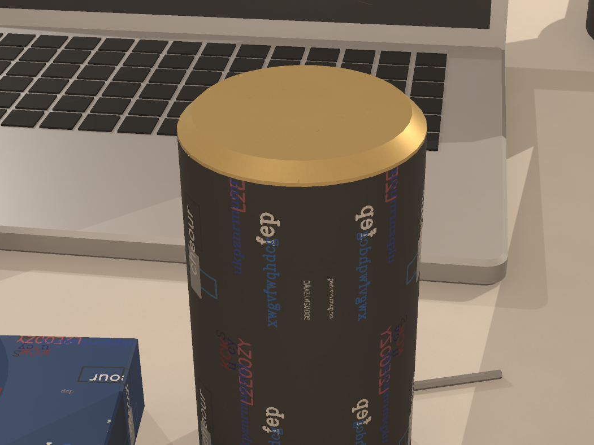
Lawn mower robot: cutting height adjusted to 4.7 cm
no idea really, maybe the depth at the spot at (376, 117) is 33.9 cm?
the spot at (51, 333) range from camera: 42.4 cm
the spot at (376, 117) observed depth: 29.8 cm
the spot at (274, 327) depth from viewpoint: 30 cm
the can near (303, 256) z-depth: 28.7 cm
